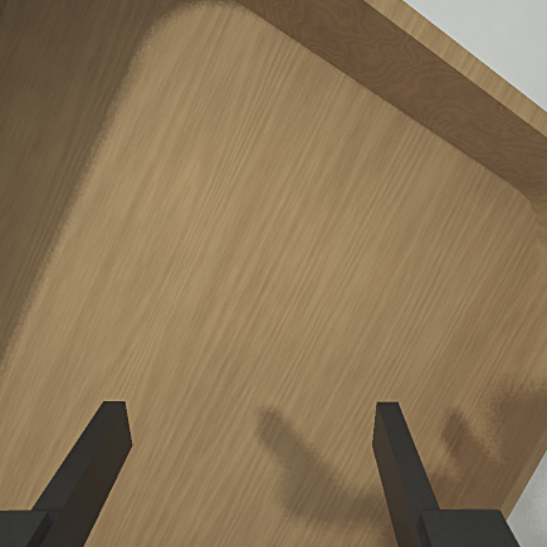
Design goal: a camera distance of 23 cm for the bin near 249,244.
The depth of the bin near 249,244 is 18 cm.
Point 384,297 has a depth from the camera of 19 cm.
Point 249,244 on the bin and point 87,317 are 8 cm apart.
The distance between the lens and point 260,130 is 17 cm.
